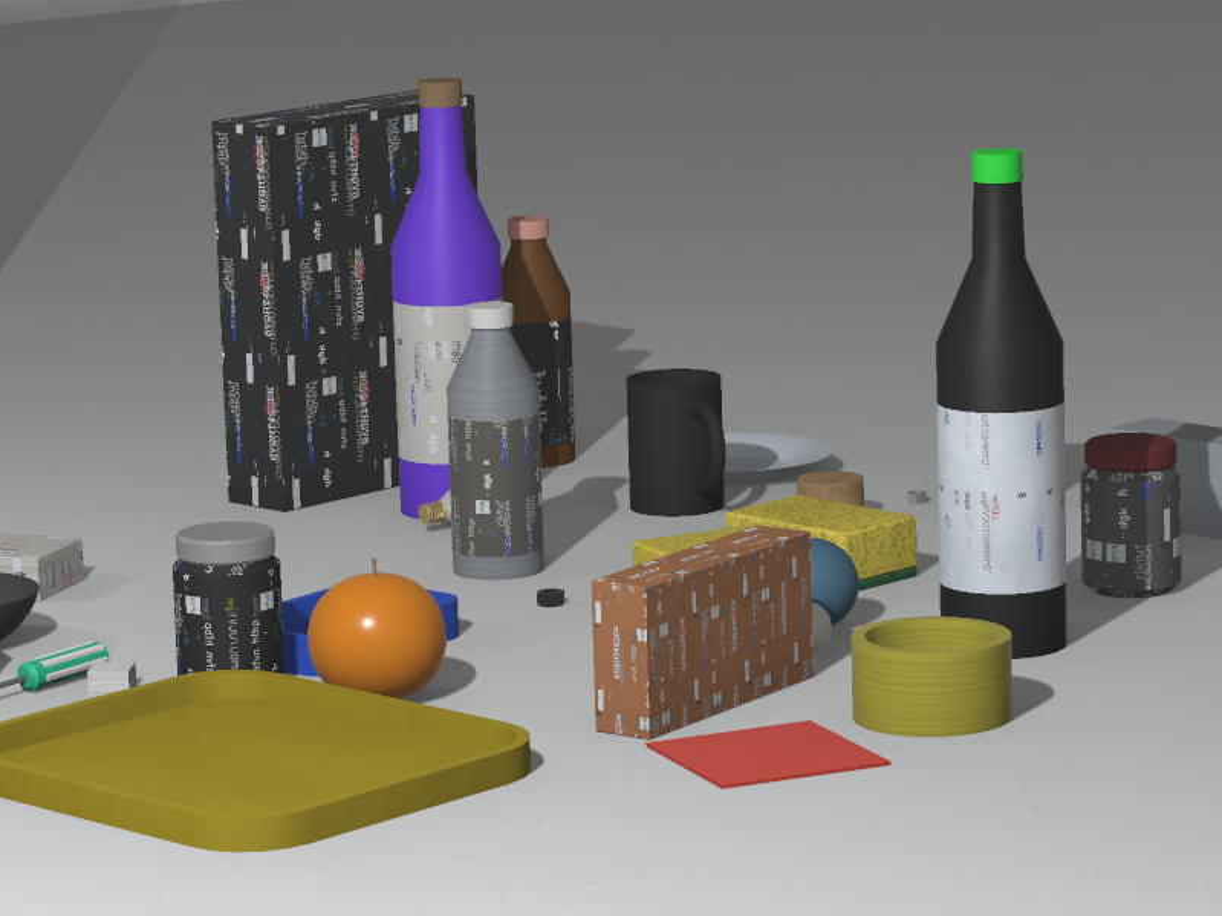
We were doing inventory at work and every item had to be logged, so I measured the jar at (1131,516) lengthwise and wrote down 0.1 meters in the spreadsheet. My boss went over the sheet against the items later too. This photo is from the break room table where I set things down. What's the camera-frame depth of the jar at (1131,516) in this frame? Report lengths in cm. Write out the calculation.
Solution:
Actual span ≈ 10.0 cm (as stated)
Edge pixels: (1131, 433), (1131, 597)
Apparent span = 597 − 433 = 164 px
Focal length ≈ 4790 px
Distance from the camera = focal length × actual span / apparent span = 4790 × 10.0 / 164 = 292.1 cm
